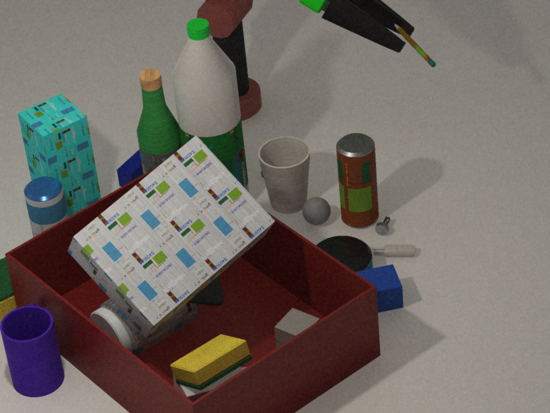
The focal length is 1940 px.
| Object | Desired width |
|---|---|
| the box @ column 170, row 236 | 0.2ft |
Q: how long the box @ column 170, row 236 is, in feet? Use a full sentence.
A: The overall length of the box @ column 170, row 236 works out to 0.7ft.
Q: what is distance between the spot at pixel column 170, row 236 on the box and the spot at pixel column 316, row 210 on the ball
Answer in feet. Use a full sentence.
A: The vector from the spot at pixel column 170, row 236 on the box to the spot at pixel column 316, row 210 on the ball has a length of 1.1ft.
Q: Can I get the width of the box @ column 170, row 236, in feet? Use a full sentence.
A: The width across the box @ column 170, row 236 works out to 0.5ft.
